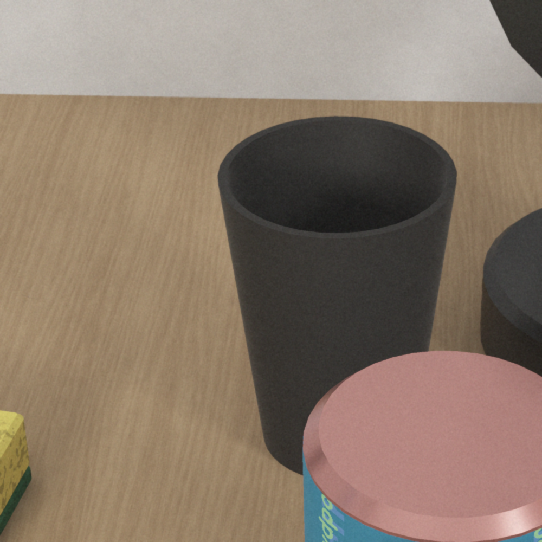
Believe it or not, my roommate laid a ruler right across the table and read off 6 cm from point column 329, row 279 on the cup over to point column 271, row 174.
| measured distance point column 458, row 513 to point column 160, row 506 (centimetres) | 18 |
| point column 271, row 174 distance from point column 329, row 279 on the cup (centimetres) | 6 |
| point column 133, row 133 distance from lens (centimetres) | 74 |
